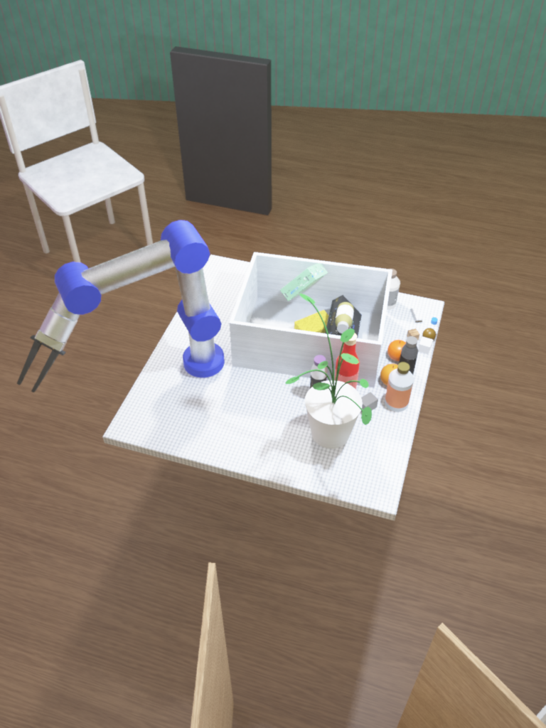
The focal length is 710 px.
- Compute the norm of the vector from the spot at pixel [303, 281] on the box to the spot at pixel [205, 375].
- 0.37 m
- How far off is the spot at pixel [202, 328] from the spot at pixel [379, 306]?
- 0.57 m
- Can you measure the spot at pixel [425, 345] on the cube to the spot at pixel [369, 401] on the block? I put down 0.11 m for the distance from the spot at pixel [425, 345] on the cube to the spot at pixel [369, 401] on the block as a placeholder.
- 0.27 m
